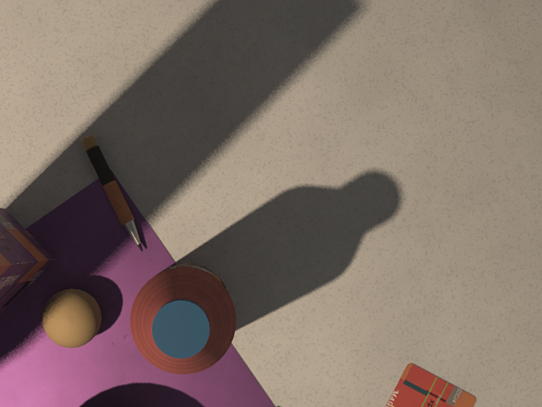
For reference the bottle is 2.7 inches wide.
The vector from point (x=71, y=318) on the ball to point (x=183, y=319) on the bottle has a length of 7 inches.
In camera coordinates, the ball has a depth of 28.2 inches.
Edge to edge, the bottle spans 2.7 inches.
